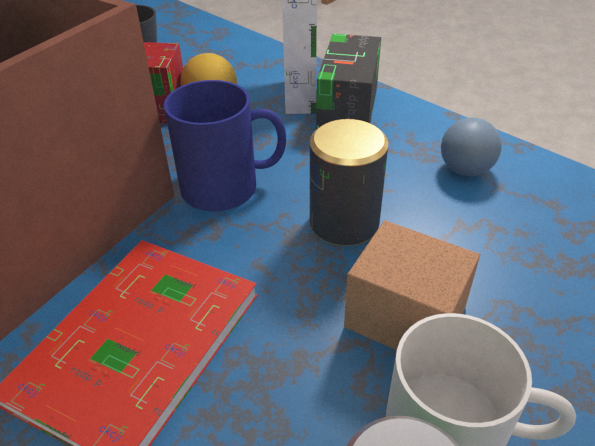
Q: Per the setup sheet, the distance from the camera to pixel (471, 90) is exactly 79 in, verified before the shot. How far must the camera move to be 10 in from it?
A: 69 in
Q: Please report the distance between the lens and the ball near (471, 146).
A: 21 in
